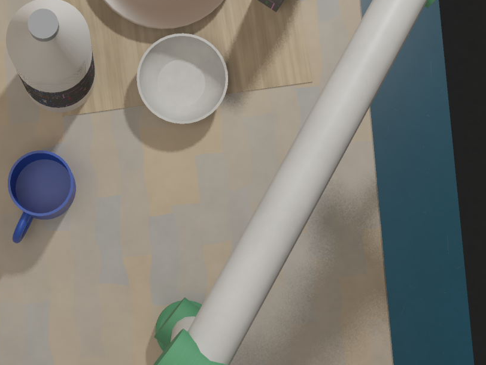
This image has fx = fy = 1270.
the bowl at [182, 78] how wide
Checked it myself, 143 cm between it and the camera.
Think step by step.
Distance ≈ 143.0 cm (as stated)
Endpoints: (141, 98), (222, 58)
Size in the image = √((222 − 141)² + (98 − 58)²) = 90 px
Actual size = distance × size in the image / focal length = 143.0 × 90 / 1270 = 10.1 cm
